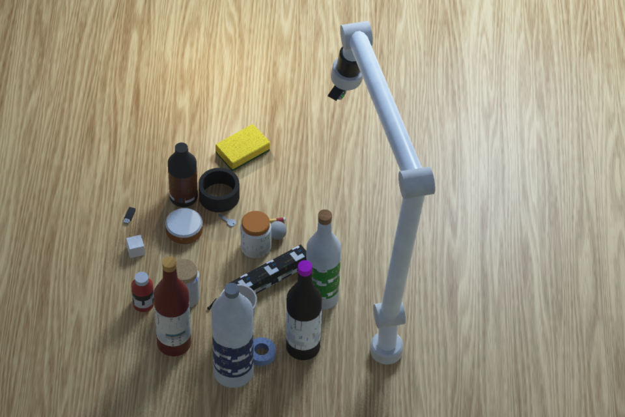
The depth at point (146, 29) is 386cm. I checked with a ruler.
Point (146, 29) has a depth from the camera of 386cm.
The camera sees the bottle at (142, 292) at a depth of 344cm.
